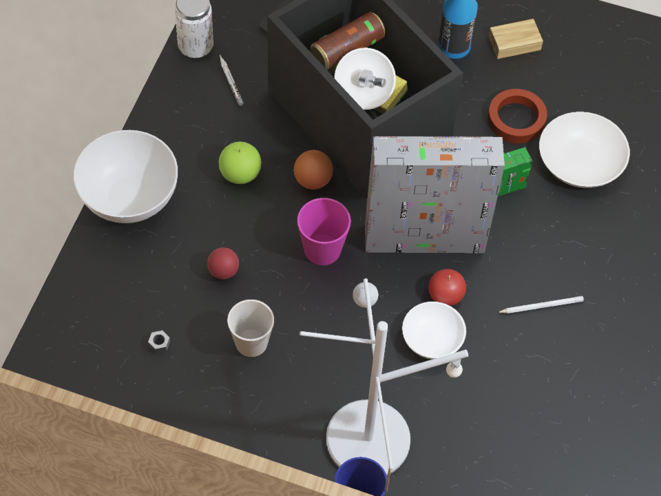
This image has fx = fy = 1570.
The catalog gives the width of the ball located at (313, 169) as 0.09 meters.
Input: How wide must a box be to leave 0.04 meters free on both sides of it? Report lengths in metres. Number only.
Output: 0.17
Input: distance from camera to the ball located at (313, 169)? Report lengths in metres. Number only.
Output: 3.65
